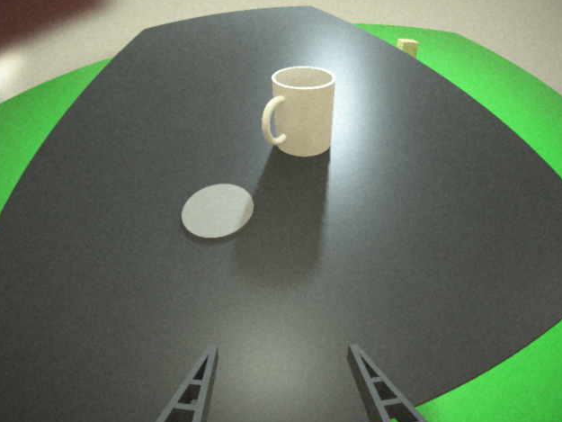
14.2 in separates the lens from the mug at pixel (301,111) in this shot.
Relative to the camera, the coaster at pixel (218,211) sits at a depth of 13.4 in.
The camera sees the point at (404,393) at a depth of 7.8 in.
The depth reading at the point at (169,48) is 36.7 in.
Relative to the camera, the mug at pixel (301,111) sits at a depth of 14.2 in.
